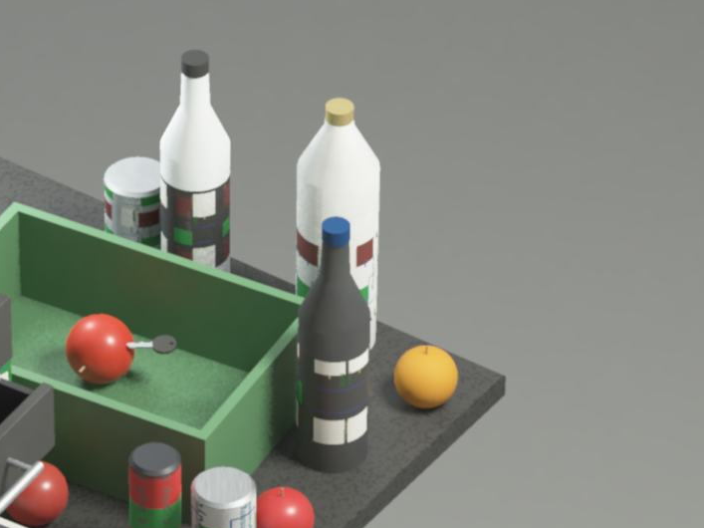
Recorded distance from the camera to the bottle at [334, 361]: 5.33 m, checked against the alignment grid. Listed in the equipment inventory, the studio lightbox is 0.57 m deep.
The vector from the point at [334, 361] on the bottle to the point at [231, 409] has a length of 0.12 m.
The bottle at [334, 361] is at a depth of 5.33 m.
